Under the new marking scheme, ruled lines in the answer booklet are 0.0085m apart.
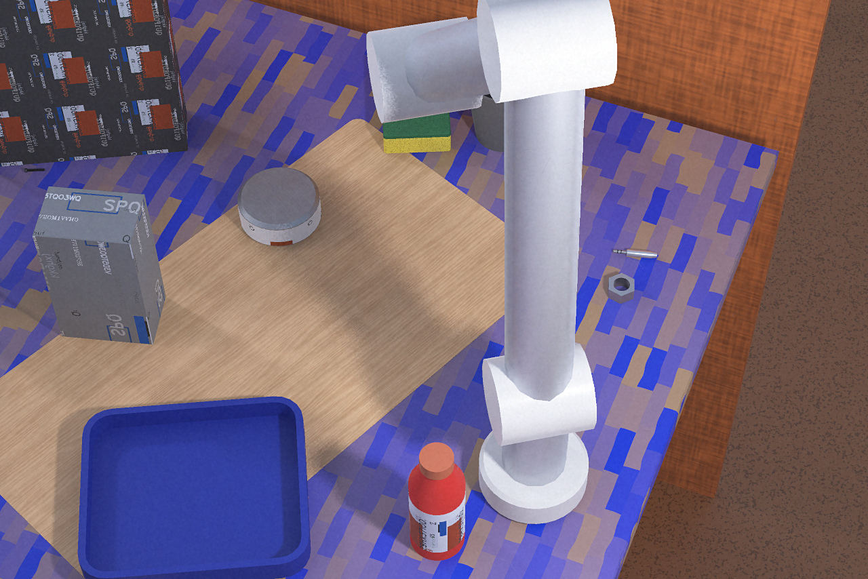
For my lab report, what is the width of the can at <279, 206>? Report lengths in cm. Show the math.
Distance from the camera ≈ 181.3 cm
Opposite edges: (238, 210), (320, 203)
Size in the image = √((320 − 238)² + (210 − 203)²) = 82 px
Focal length ≈ 1770 px
Physical size = distance from the camera × size in the image / focal length = 181.3 × 82 / 1770 = 8.4 cm
